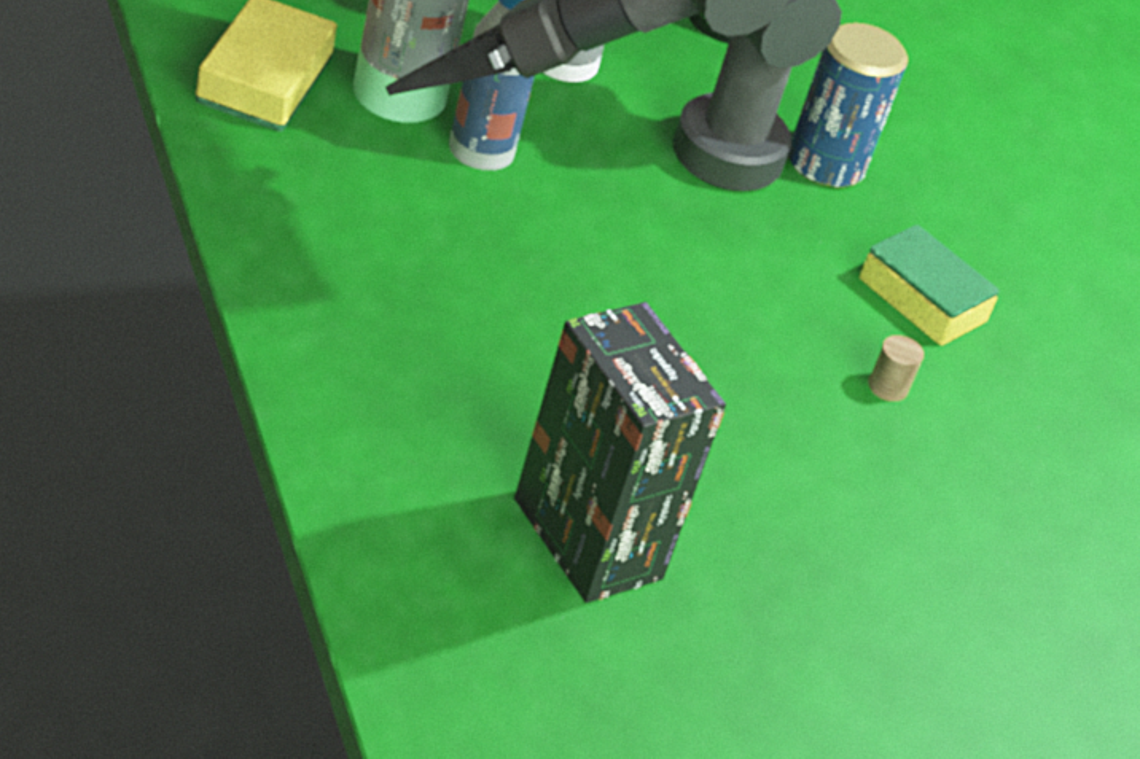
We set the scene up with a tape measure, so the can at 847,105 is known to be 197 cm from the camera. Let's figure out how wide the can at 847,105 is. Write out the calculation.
Distance = 197.0 cm, as given
Edge pixels: (808, 91), (884, 119)
Span in pixels = √((884 - 808)² + (119 - 91)²) = 81 px
Focal length ≈ 2410 px
Physical span = distance × span in pixels / focal length = 197.0 × 81 / 2410 = 6.6 cm
